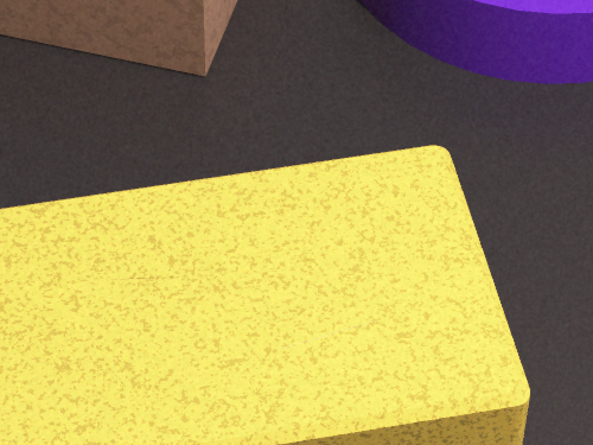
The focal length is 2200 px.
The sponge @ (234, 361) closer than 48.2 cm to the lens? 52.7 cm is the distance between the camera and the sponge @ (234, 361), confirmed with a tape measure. No
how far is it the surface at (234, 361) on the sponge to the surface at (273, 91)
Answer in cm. 14 cm
